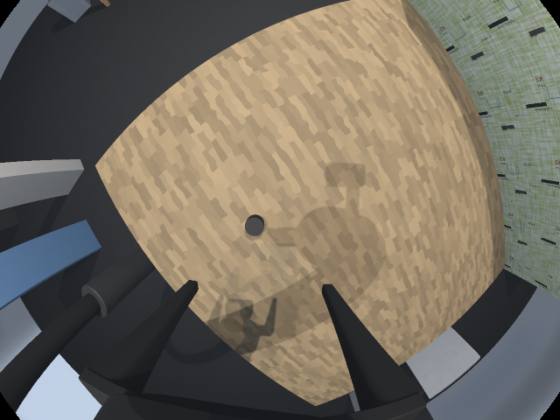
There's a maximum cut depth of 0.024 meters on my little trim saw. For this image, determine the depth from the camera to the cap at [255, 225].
0.287 meters.

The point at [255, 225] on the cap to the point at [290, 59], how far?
0.261 meters.

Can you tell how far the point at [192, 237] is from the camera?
0.308 meters.

